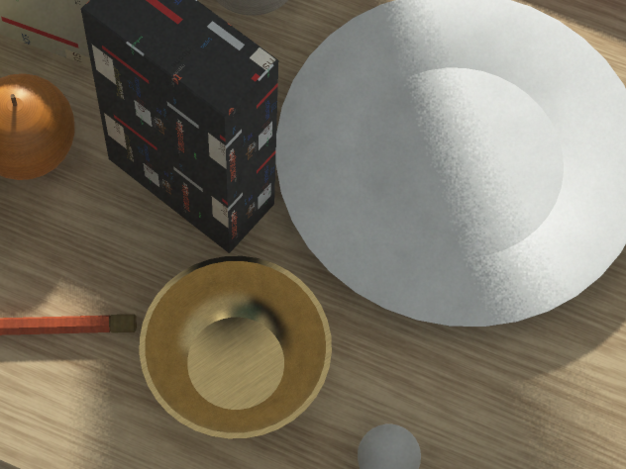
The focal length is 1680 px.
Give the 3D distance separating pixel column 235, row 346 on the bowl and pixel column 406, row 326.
9.5 centimetres

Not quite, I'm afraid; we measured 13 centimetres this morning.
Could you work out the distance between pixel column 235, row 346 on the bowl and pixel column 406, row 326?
13 centimetres

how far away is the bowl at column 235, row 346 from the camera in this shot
125.3 centimetres

